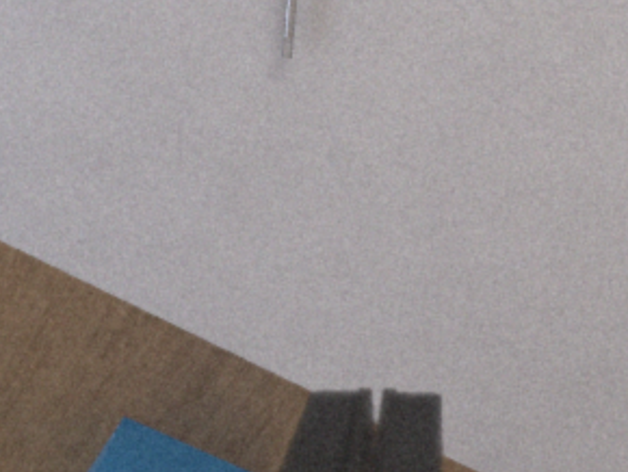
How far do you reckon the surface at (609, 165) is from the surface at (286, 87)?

~154 mm

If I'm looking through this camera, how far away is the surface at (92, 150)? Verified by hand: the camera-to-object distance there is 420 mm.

420 mm

